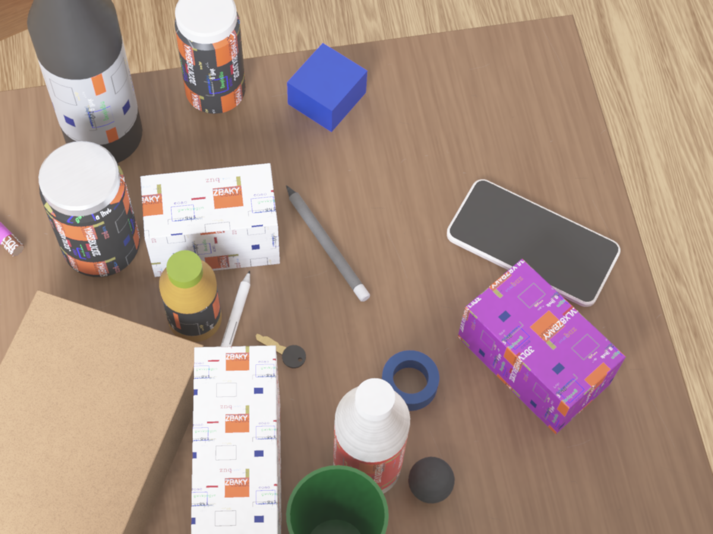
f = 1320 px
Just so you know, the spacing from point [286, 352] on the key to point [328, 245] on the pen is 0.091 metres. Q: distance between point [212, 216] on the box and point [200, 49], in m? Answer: 0.129 metres
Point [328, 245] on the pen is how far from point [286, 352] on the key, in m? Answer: 0.091 metres
